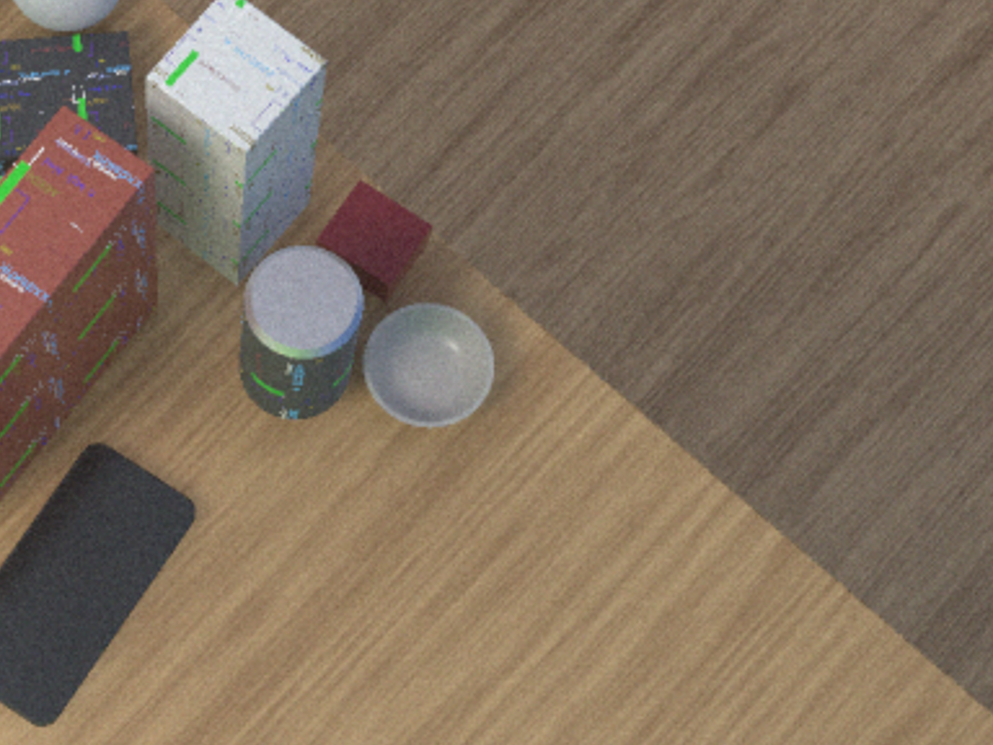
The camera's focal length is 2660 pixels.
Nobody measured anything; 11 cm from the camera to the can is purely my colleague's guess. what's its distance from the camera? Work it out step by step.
Real size ≈ 6.2 cm
Edge pixels: (241, 327), (355, 337)
Size in pixels = √((355 − 241)² + (337 − 327)²) = 114 px
Distance from the camera = focal length × real size / size in pixels = 2660 × 6.2 / 114 = 144.7 cm
